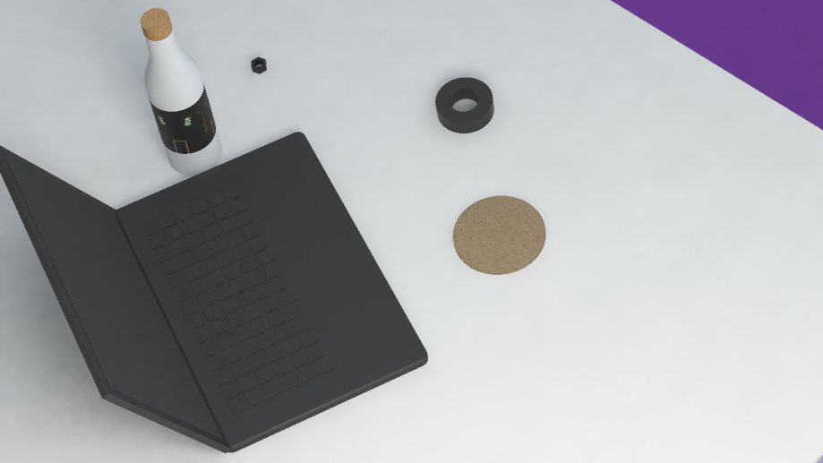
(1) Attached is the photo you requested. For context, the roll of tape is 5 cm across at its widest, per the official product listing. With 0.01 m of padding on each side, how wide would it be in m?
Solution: 0.07 m.
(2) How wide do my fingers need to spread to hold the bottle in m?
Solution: ~0.05 m.
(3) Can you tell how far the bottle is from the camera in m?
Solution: ~1.98 m.
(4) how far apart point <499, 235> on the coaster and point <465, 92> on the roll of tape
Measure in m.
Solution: ~0.15 m.
